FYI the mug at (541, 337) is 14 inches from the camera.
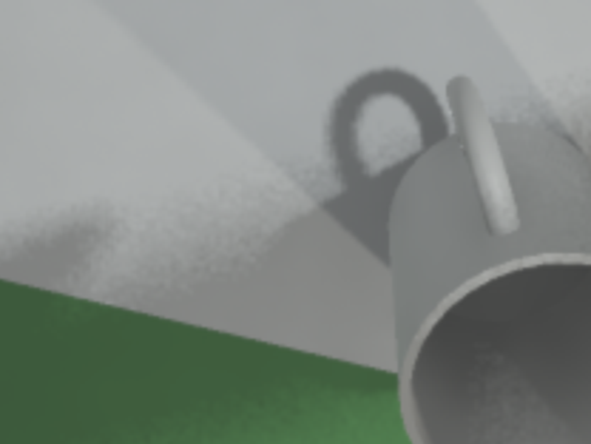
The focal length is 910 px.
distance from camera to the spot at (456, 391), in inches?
12.6 inches
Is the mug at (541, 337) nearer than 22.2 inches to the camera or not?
yes
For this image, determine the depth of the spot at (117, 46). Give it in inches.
13.5 inches
